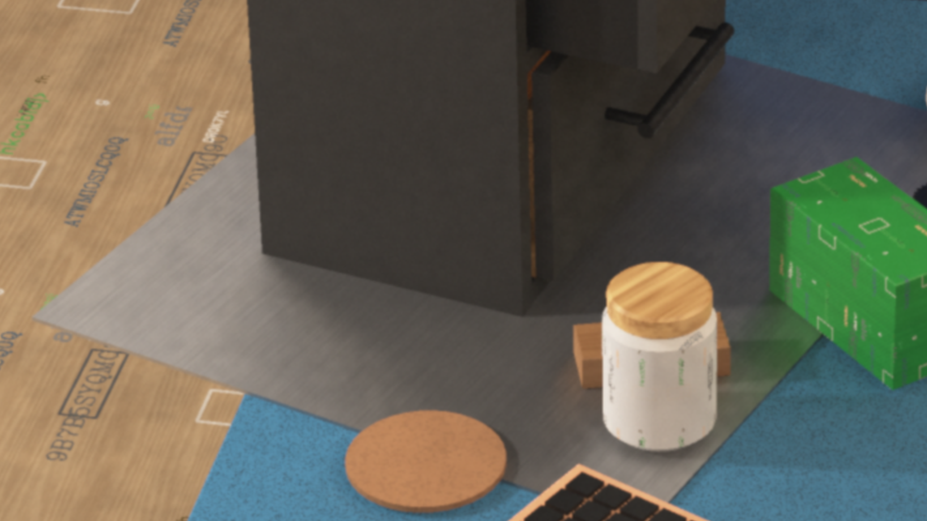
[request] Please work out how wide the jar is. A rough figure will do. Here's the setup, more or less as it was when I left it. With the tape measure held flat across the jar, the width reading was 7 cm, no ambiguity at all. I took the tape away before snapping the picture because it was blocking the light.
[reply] 7 cm.
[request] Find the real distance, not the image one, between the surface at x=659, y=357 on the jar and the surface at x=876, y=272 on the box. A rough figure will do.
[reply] 16 cm.
